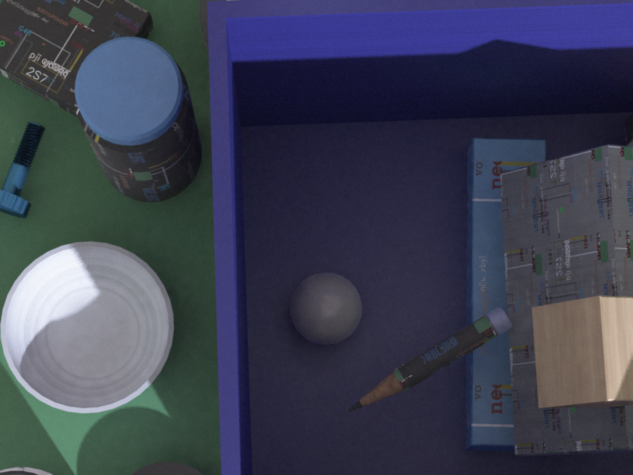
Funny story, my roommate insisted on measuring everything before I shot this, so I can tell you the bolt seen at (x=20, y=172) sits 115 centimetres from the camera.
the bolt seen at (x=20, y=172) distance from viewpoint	115 centimetres.
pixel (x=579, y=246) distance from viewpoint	103 centimetres.
